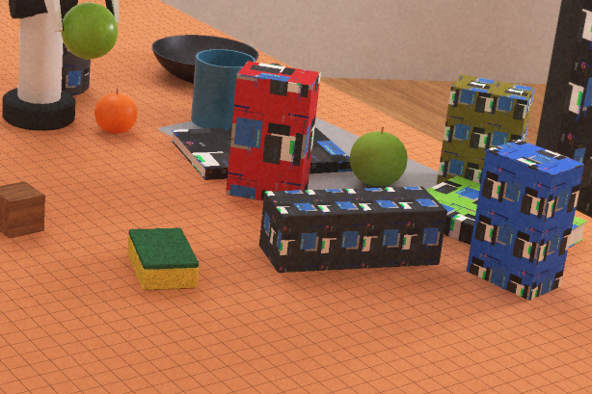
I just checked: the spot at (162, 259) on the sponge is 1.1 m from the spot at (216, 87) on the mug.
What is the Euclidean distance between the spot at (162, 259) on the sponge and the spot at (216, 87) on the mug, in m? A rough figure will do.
1.1
